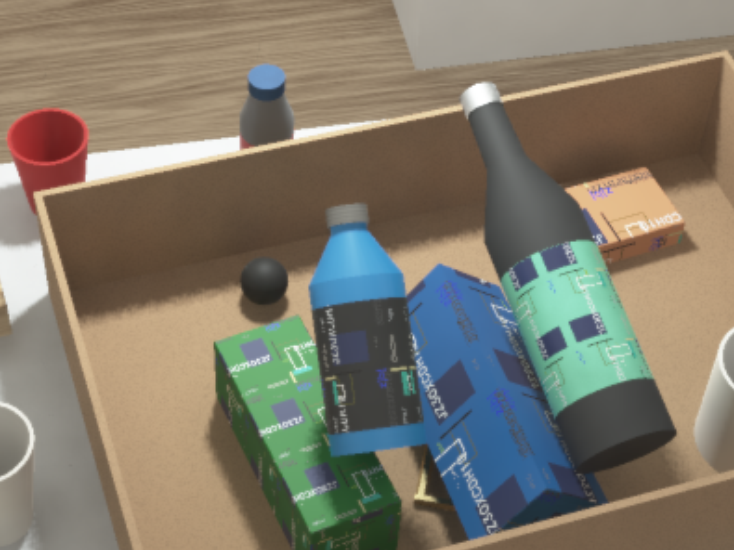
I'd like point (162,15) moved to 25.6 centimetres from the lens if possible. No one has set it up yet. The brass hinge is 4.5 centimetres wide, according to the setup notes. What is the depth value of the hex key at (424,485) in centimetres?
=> 126.3 cm
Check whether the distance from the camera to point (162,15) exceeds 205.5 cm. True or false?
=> true
